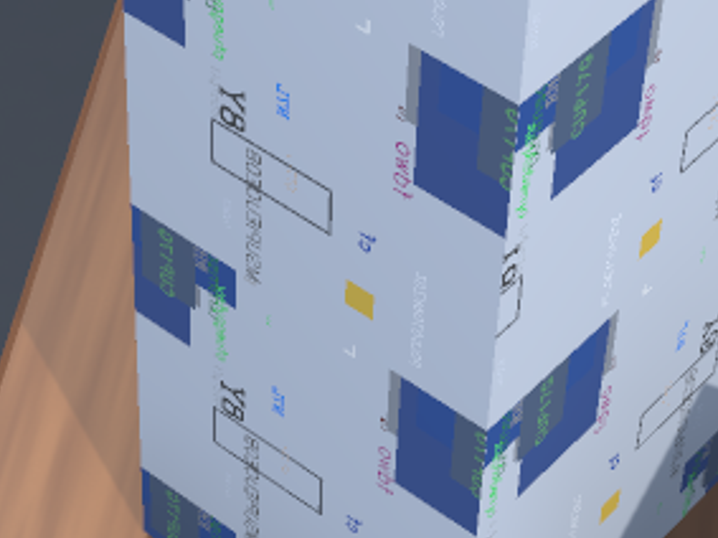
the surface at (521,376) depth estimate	13 in.
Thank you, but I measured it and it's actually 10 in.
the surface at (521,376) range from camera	10 in.
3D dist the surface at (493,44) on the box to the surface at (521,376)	2 in.
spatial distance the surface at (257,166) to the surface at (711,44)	2 in.
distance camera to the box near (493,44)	9 in.
